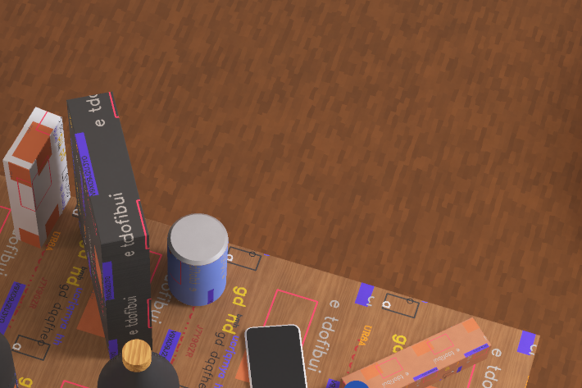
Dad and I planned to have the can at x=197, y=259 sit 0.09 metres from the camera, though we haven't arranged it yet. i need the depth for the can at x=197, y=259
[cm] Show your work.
Physical span ~ 7.2 cm
Edges: (167, 260), (226, 260)
Span in pixels = 226 - 167 = 59 px
Focal length ~ 1630 px
Depth = focal length * physical span / span in pixels = 1630 * 7.2 / 59 = 198.9 cm
